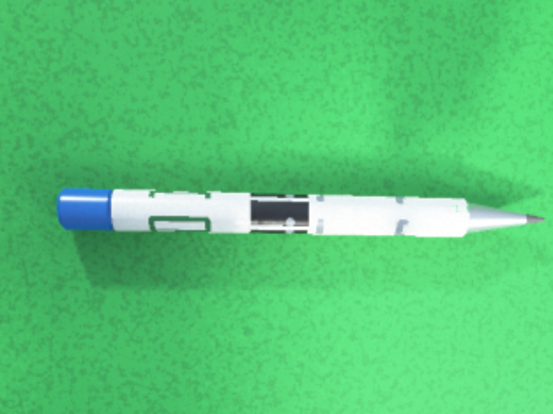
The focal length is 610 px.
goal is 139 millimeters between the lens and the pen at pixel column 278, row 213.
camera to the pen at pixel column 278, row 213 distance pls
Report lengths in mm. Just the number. 157
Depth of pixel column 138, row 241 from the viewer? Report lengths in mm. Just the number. 165
